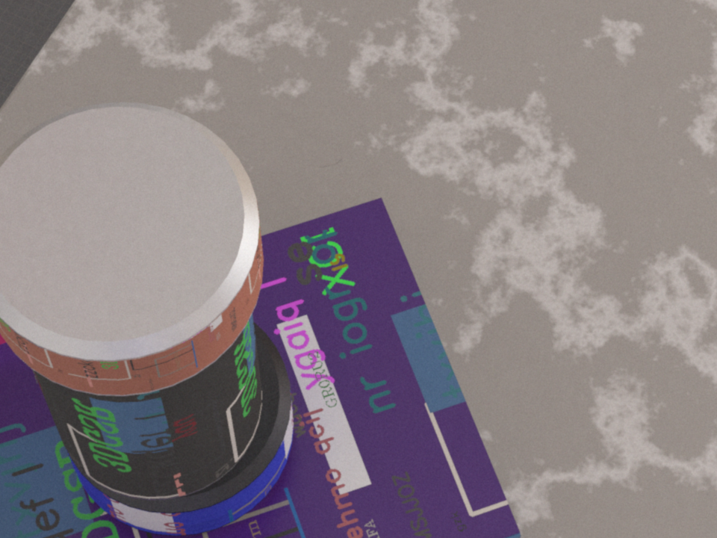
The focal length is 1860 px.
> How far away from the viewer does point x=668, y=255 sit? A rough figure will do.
76 cm.
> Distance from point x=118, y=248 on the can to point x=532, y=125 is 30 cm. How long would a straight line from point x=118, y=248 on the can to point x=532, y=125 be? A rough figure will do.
30 cm.
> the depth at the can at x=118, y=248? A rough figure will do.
55 cm.
